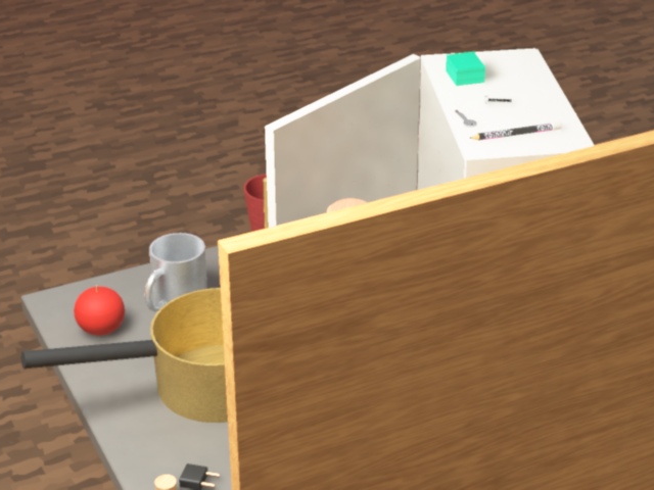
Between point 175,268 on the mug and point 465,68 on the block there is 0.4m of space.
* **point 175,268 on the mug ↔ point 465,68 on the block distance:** 0.4m.
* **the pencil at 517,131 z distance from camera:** 1.6m.
